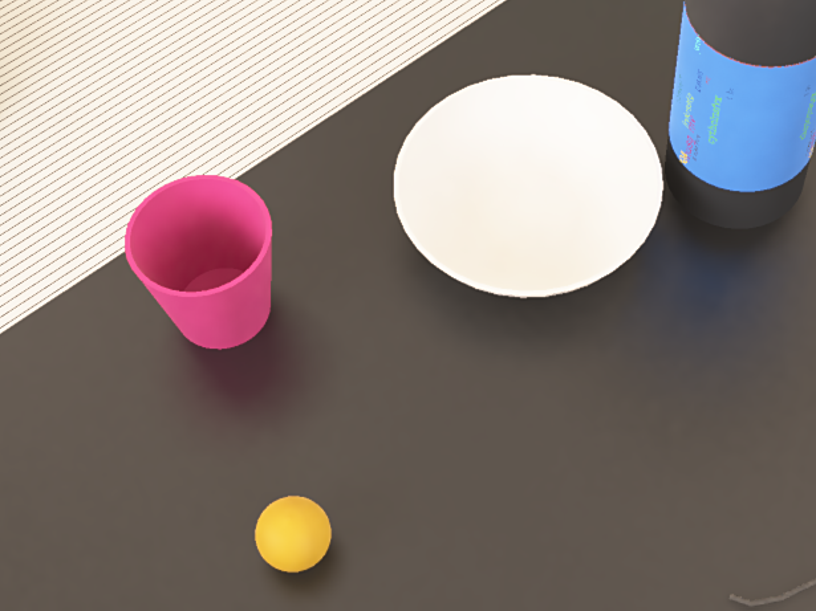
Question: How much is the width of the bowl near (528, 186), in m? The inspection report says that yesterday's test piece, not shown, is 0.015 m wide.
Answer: 0.159

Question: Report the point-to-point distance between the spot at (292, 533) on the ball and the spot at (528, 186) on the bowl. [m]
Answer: 0.275

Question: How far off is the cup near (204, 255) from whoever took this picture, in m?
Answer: 0.921

